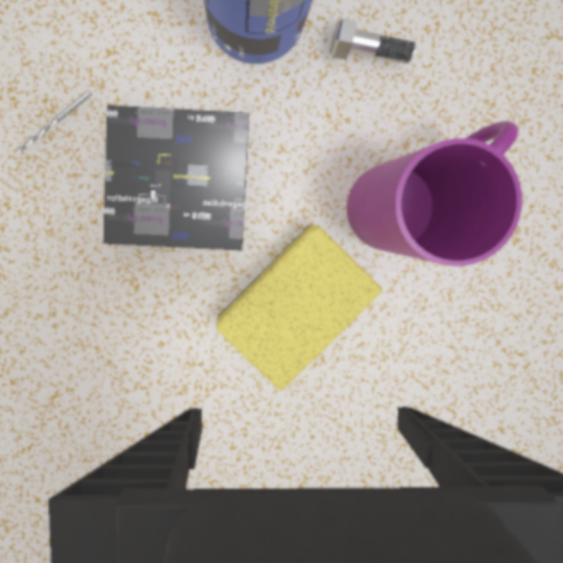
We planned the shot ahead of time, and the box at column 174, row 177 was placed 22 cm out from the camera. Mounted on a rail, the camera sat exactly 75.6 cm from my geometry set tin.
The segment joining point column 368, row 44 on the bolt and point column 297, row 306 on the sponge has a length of 15.6 cm.
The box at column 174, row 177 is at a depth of 22 cm.
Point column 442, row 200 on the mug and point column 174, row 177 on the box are 15.8 cm apart.
